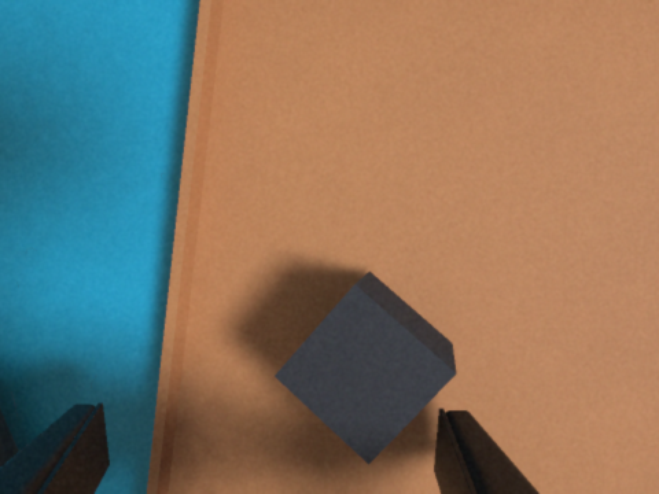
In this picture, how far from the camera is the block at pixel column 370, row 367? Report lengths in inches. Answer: I'd say 4.6 in.
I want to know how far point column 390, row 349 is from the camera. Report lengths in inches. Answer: 4.6 in.
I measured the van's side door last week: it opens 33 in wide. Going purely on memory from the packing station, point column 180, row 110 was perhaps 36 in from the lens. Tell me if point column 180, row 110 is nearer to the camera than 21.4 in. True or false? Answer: True.
